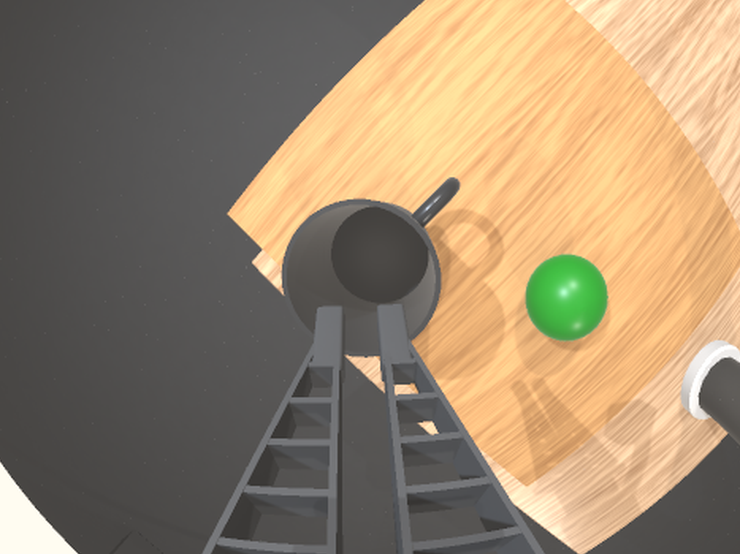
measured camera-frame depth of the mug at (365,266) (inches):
11.7
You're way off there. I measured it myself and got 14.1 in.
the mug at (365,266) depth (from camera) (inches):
14.1
